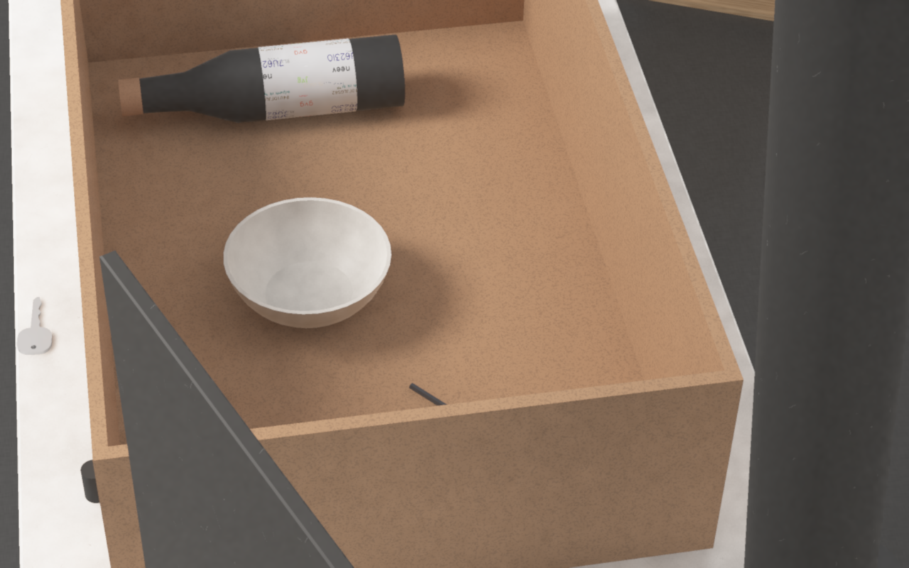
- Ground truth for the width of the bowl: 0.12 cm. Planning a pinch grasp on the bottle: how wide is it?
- I'd put it at 0.06 m.
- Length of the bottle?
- Around 0.23 m long.
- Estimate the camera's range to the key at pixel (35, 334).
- I'd say 1.48 m.
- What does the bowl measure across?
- It looks closer to 0.12 m, so I'd double-check that 0.12 cm.
